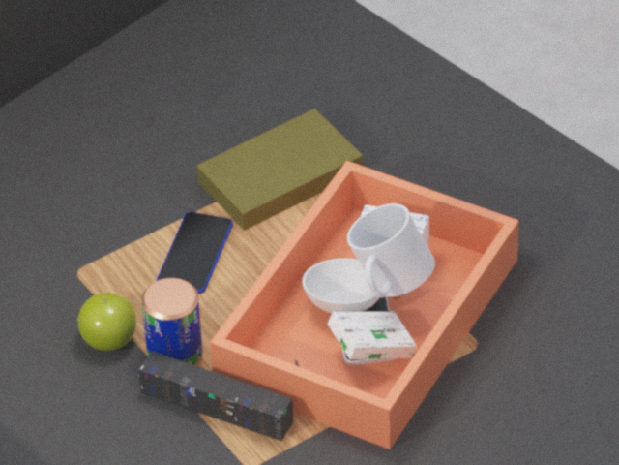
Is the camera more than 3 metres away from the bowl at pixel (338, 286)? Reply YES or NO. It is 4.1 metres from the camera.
YES.
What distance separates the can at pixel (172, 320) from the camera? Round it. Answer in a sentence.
Measured from the camera, the can at pixel (172, 320) is 3.9 metres away.
